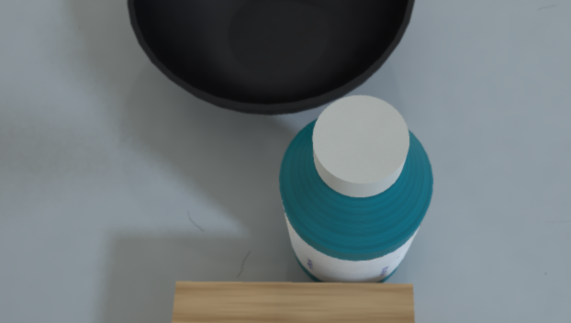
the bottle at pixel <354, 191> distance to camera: 18.6 centimeters
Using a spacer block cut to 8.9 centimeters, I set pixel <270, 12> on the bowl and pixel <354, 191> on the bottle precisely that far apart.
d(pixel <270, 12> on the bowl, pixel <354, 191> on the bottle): 8.9 centimeters
